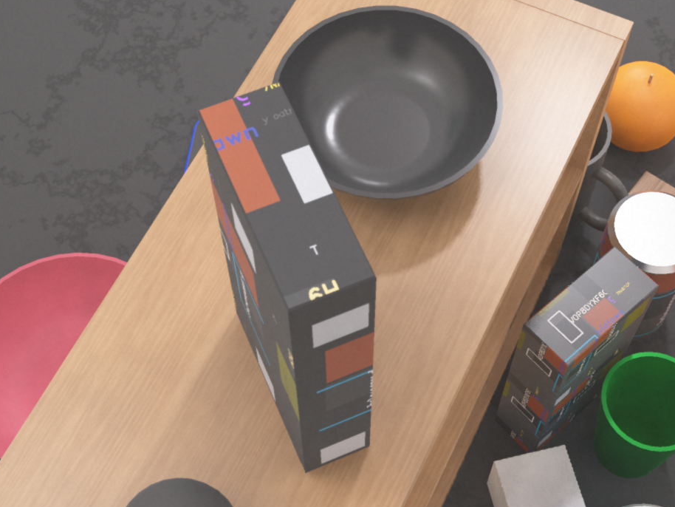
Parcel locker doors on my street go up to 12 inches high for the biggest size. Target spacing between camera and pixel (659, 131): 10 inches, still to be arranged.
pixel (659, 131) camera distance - 38.2 inches
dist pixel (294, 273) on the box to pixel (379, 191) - 8.7 inches
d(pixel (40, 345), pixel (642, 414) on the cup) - 17.9 inches
